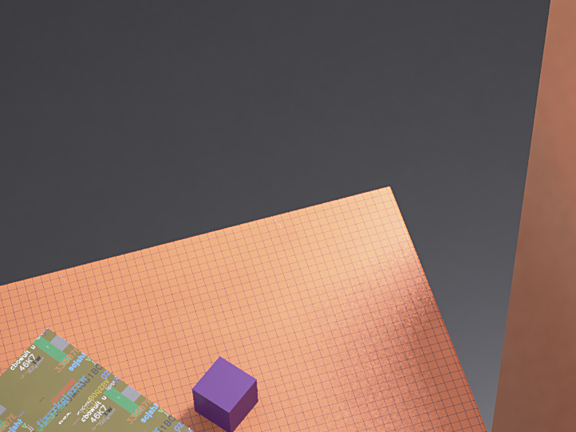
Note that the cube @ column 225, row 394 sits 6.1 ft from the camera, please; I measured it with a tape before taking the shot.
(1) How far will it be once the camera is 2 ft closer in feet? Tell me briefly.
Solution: That would be 4.1 ft.
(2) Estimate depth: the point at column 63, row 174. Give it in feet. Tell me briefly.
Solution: The depth is 9.5 ft.
